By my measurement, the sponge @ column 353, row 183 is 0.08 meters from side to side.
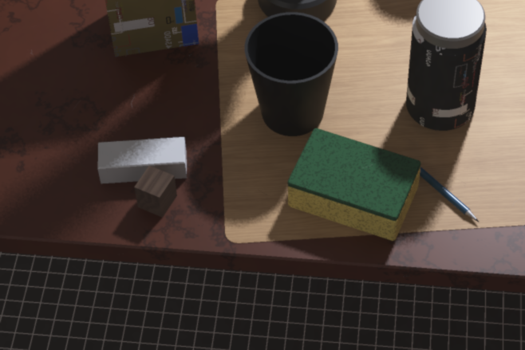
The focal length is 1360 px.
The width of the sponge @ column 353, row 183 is 0.08 meters.
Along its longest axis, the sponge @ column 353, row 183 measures 0.11 meters.
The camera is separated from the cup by 1.36 meters.
